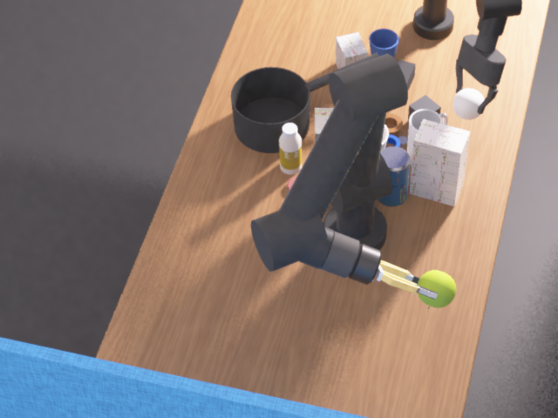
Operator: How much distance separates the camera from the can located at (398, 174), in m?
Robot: 2.73 m
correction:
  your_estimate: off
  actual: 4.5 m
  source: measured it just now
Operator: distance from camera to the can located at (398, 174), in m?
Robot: 4.5 m
